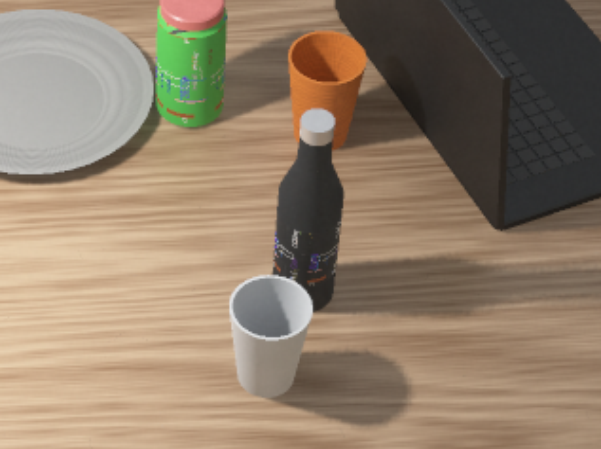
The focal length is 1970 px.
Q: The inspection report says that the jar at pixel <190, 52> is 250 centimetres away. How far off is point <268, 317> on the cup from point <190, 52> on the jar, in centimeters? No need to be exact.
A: ~39 centimetres.
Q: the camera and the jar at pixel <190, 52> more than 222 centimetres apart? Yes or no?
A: Yes.
